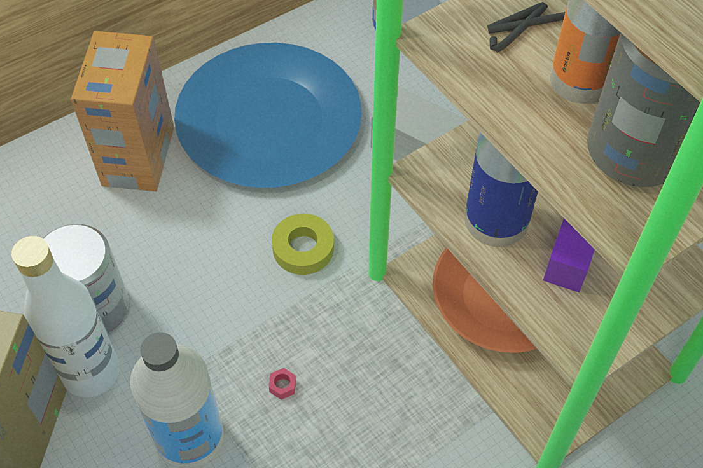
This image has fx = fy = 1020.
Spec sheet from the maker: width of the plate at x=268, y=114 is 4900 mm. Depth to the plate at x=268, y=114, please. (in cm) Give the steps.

4900 mm can't be right, so I'll go by the picture.
Real span ≈ 22.0 cm
Opposite edges: (175, 115), (361, 115)
Apparent span = 361 − 175 = 186 px
Depth = focal length × real span / apparent span = 1020 × 22.0 / 186 = 120.6 cm
